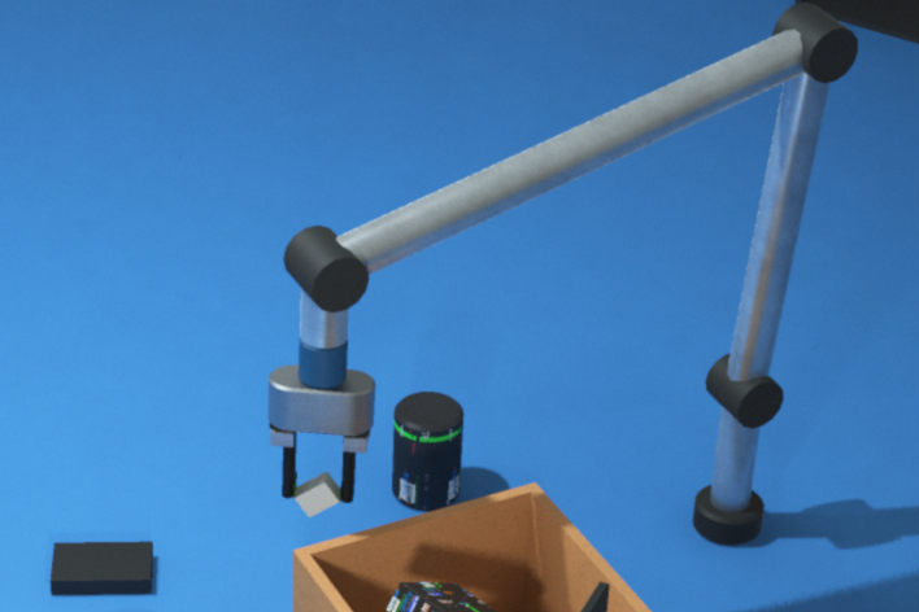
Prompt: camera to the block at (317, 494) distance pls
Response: 2.29 metres

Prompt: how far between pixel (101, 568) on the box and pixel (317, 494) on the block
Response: 0.31 metres

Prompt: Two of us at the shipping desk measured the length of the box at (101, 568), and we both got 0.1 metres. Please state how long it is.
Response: 0.1 metres

